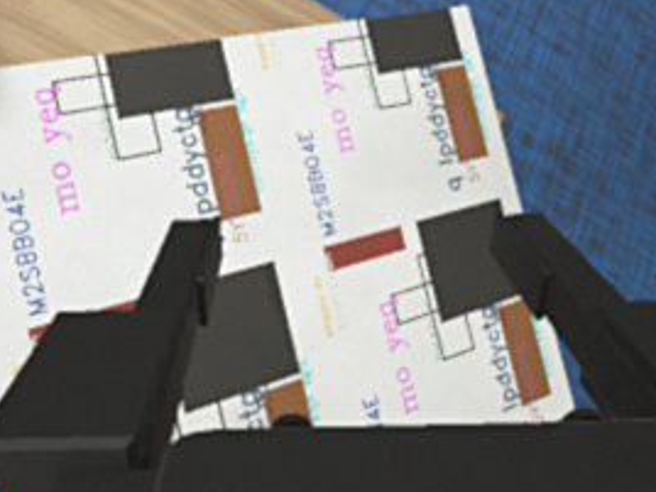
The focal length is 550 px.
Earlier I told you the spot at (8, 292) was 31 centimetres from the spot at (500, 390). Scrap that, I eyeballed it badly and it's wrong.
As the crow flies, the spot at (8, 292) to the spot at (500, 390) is 22 centimetres.
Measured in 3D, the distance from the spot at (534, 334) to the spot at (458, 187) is 8 centimetres.
